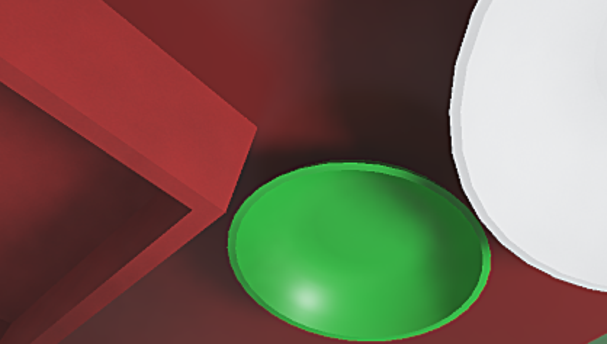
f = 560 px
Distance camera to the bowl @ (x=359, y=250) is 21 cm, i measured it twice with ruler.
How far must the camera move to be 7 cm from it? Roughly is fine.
14 cm
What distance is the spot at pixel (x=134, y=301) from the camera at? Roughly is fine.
26 cm
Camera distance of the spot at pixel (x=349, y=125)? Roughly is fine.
18 cm
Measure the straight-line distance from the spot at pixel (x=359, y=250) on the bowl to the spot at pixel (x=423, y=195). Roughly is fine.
4 cm
